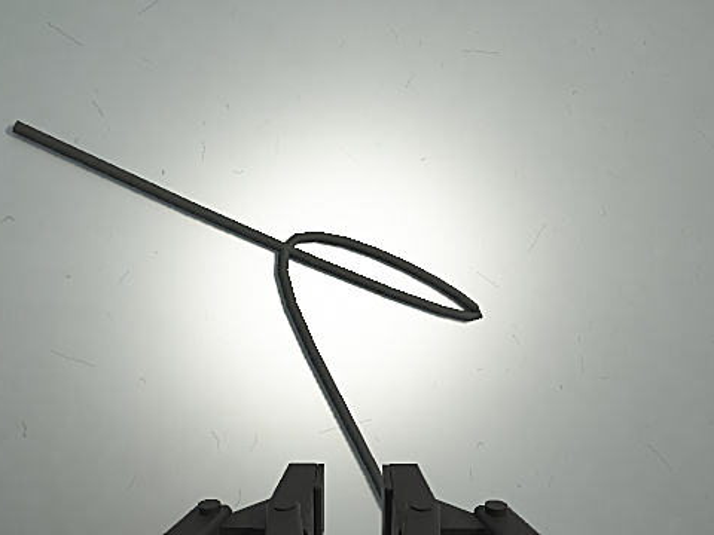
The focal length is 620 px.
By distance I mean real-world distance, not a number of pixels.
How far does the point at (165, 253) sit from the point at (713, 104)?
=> Roughly 35.4 centimeters
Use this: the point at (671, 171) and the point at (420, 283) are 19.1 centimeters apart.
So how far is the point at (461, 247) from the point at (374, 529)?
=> Roughly 12.6 centimeters
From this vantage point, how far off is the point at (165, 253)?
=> Roughly 22.7 centimeters
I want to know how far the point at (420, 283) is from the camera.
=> Roughly 27.1 centimeters
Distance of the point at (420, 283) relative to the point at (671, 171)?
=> 19.1 centimeters
